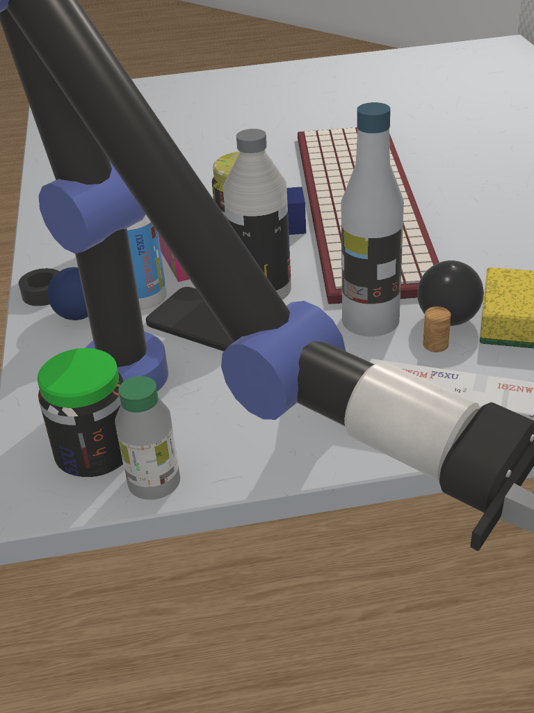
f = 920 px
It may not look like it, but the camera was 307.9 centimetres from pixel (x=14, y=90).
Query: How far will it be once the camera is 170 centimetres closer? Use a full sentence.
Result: That would be 137.9 centimetres.
